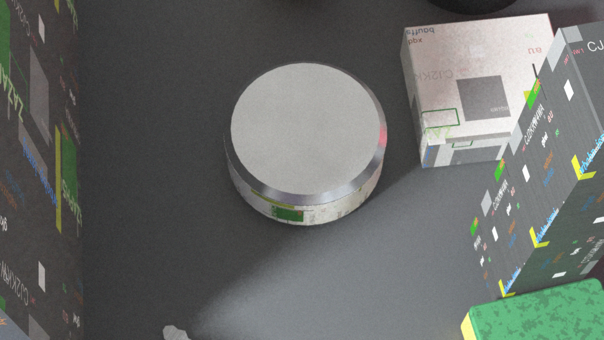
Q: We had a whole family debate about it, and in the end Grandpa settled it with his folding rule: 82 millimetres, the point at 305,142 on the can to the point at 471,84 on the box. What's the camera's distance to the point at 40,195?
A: Depth: 339 millimetres.
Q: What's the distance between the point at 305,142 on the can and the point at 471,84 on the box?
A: It comes to 82 millimetres.
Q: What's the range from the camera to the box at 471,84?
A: It's 417 millimetres away.
